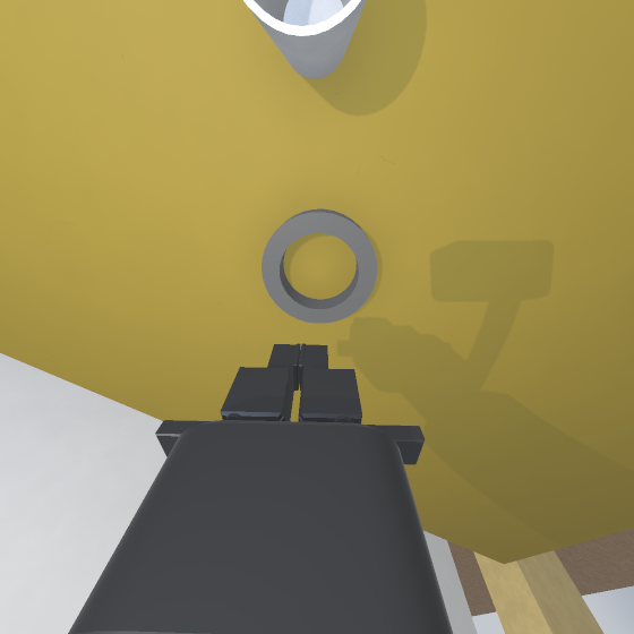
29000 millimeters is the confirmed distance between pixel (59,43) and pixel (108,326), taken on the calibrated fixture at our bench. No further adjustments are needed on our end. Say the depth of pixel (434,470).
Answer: Approx. 427 millimeters
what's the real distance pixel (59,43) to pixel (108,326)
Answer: That 29000 millimeters doesn't fit this picture. I'd estimate 258 millimeters.
